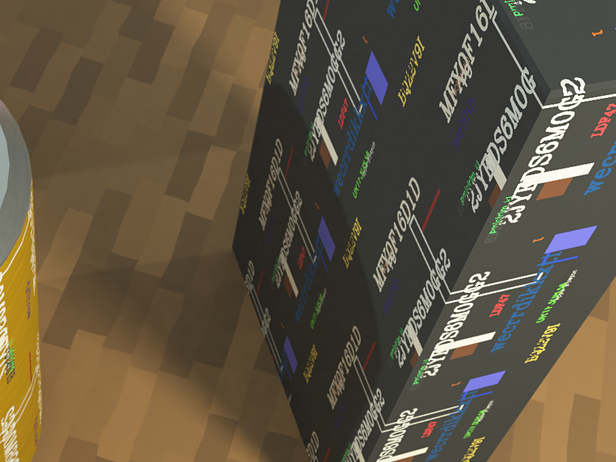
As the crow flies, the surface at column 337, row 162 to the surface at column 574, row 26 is 3 inches.
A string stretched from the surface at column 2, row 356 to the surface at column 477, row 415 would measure 4 inches.
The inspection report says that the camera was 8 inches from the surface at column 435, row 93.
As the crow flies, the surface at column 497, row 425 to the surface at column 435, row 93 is 4 inches.
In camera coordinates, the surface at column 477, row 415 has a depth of 11 inches.
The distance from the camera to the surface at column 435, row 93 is 8 inches.
